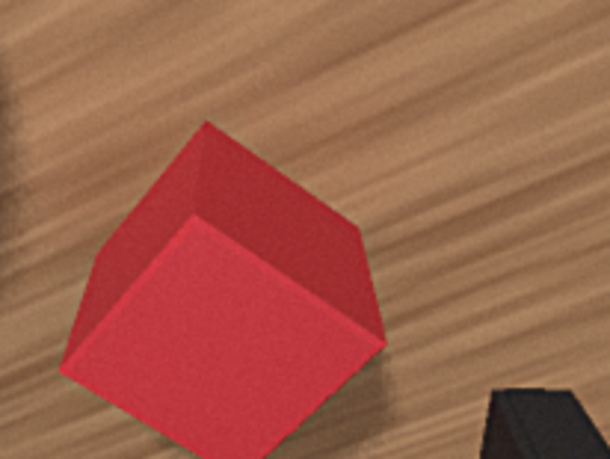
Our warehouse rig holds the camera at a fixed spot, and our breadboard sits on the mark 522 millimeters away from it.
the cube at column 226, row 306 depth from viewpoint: 119 millimeters
